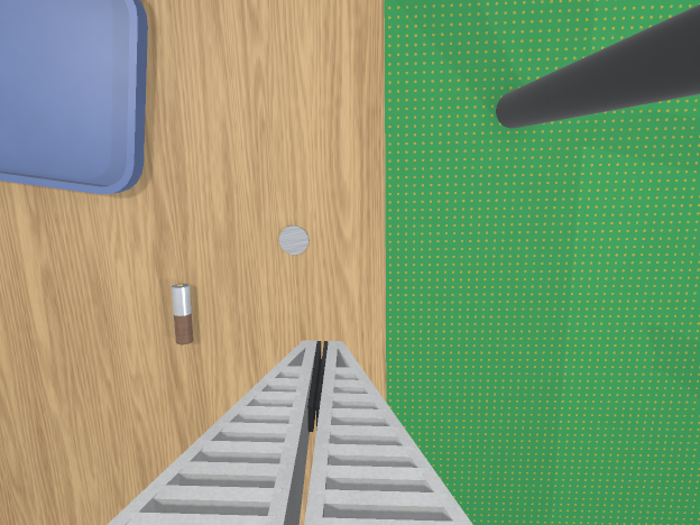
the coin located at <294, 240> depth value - 0.386 metres
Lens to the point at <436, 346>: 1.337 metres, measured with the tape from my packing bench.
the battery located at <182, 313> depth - 0.393 metres
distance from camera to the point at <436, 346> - 1.337 metres
